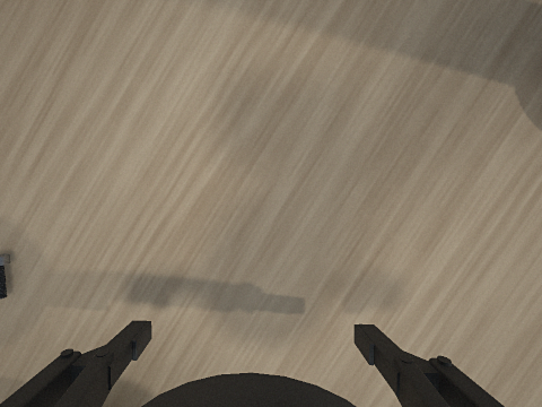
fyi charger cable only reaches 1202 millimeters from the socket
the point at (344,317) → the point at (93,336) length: 163 millimeters
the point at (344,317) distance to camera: 162 millimeters
